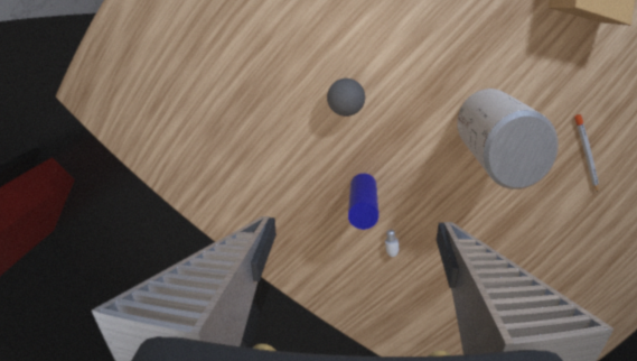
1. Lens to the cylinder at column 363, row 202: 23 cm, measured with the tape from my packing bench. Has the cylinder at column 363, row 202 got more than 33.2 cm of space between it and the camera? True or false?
False.
